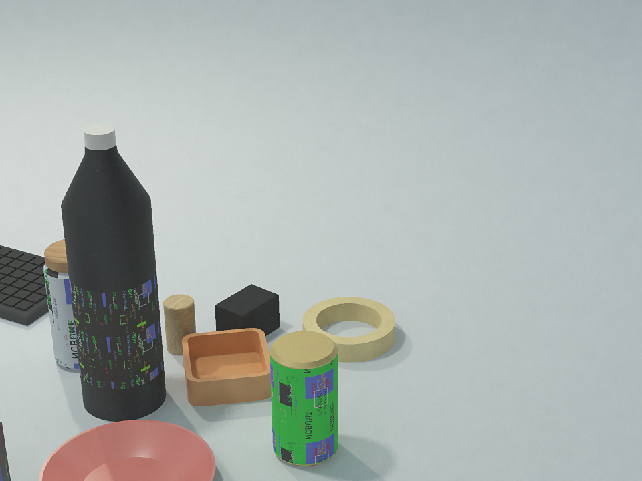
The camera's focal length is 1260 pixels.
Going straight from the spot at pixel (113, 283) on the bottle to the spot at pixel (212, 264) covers 1.3 ft.
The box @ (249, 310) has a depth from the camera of 4.7 ft.
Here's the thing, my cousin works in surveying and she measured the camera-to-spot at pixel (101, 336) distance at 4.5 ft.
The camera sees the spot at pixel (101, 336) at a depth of 4.5 ft.
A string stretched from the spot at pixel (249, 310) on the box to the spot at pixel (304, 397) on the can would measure 0.9 ft.
